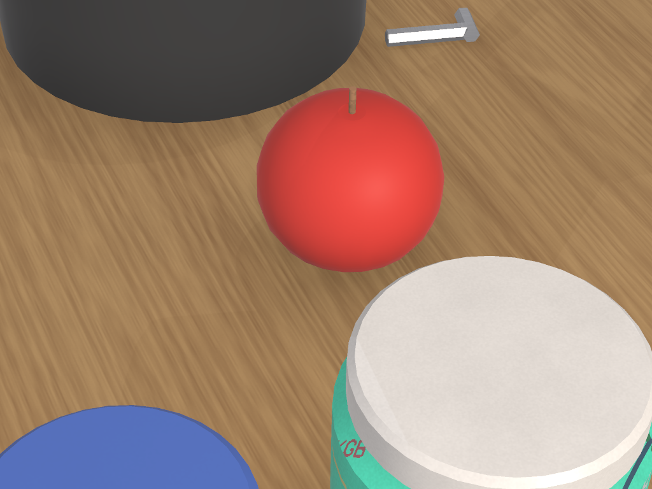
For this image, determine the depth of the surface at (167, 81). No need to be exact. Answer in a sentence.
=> It's 0.57 m away.
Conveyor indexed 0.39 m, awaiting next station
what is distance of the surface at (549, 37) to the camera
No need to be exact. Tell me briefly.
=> About 0.63 m from the camera.
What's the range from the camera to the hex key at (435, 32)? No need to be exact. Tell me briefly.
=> About 0.62 m.
